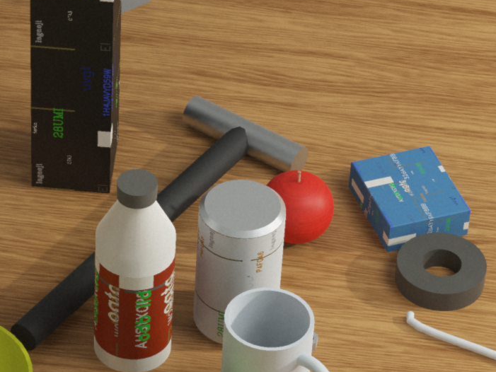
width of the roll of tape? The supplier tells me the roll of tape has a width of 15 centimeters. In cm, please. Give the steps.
Real size = 15.0 cm (as stated)
There's nothing to calculate: the width is 15.0 cm.
